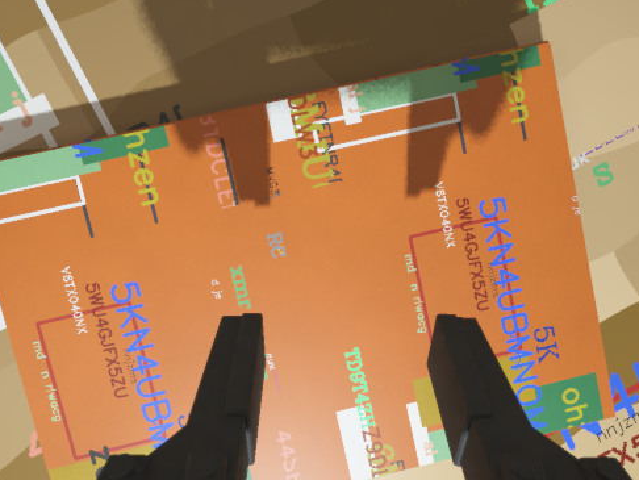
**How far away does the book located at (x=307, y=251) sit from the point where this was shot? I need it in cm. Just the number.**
16.9

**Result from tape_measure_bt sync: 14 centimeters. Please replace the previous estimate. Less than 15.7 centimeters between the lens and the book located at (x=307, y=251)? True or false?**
True

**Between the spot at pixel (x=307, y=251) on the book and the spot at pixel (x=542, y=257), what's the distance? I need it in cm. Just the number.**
7.3

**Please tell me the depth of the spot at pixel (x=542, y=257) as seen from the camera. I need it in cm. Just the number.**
14.6

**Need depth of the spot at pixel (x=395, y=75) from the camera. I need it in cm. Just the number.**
13.9

